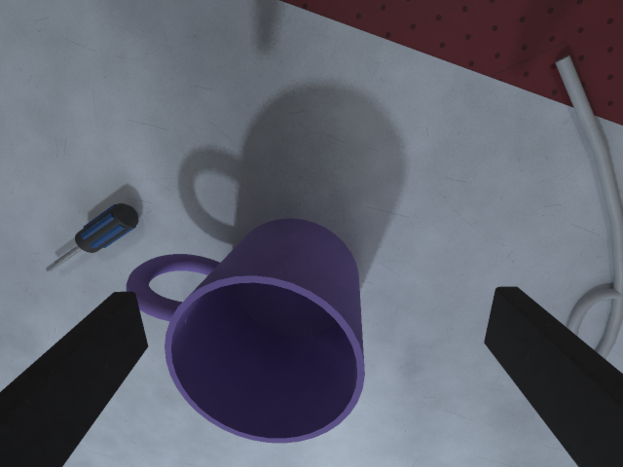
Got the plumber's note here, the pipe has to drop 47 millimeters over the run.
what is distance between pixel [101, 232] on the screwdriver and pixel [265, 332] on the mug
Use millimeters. 121
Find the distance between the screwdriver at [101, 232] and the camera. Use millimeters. 194
